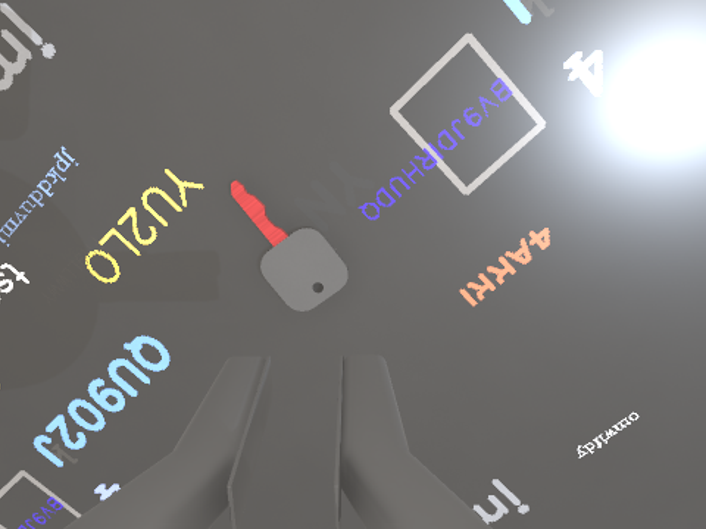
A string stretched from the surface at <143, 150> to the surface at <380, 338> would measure 4.2 in.
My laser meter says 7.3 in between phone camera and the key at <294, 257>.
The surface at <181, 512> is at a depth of 2.7 in.
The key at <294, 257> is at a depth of 7.3 in.
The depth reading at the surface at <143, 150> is 7 in.
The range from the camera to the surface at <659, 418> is 8 in.
